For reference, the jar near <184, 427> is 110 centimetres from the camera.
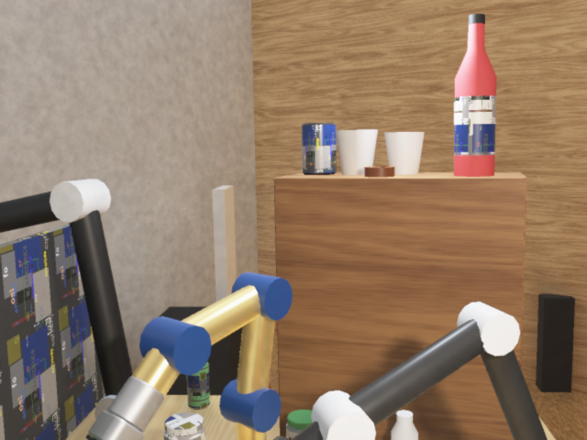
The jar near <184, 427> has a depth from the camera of 110 centimetres.
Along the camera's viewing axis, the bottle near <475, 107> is 116.5 centimetres out.
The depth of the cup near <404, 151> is 127.9 centimetres.
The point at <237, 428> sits 106.8 centimetres from the camera.
